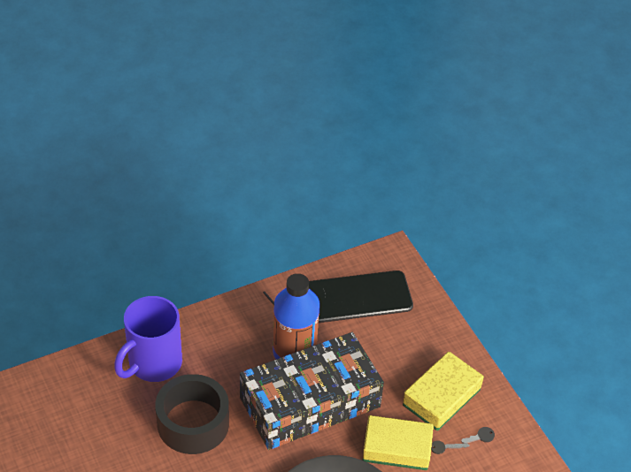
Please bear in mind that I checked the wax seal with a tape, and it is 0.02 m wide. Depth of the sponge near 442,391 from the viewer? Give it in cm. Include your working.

Real size ≈ 6.9 cm
Endpoints: (425, 372), (460, 409)
Apparent size = sqrt((460 - 425)^2 + (409 - 372)^2) = 51 px
Focal length ≈ 1330 px
Distance = focal length * real size / apparent size = 1330 * 6.9 / 51 = 179.9 cm
